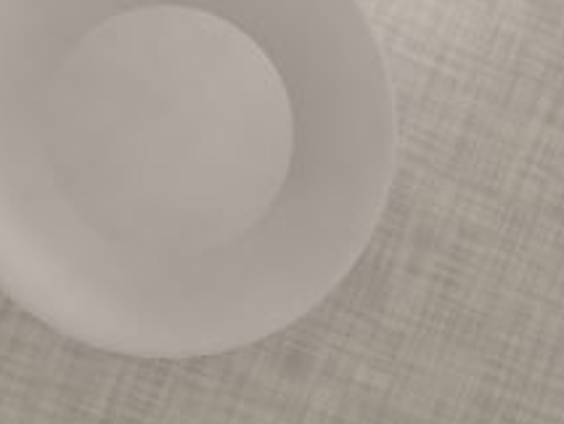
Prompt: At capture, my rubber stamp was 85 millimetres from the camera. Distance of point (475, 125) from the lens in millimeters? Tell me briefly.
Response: That's 317 millimetres.

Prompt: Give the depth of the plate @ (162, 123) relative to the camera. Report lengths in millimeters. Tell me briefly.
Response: About 296 millimetres from the camera.

